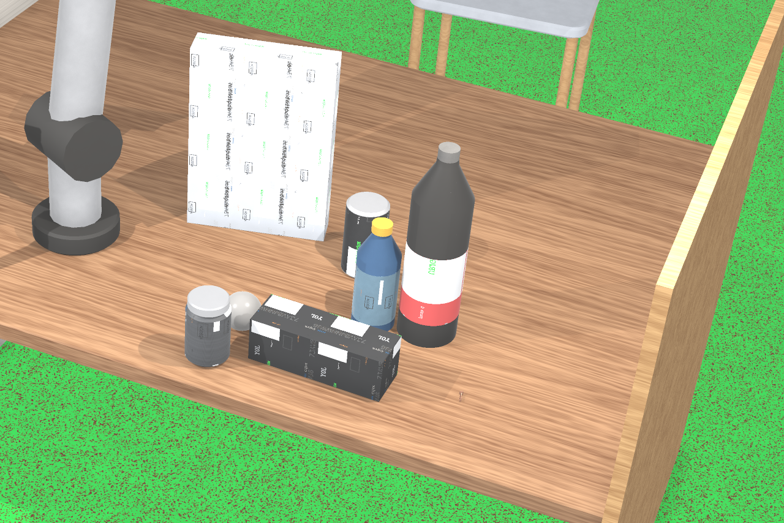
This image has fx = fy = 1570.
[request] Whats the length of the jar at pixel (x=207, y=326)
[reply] About 0.11 metres.
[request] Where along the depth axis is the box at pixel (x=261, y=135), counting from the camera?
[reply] The camera is 2.37 metres from the box at pixel (x=261, y=135).
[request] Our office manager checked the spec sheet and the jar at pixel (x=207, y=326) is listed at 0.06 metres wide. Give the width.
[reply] 0.06 metres wide.
